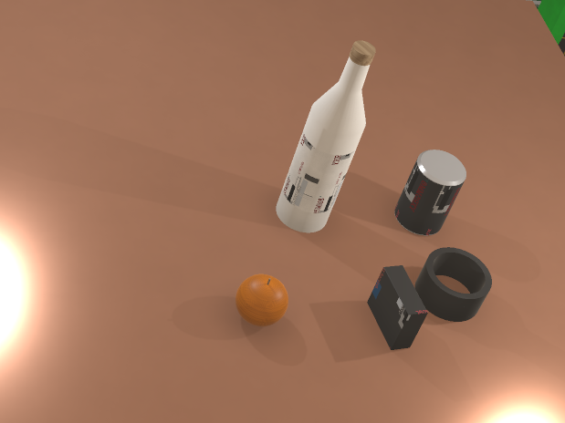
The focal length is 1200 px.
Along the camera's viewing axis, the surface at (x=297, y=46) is 2.01m out.
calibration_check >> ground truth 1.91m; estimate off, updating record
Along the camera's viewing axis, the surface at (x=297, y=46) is 1.91m out.
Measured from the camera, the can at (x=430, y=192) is 1.61m away.
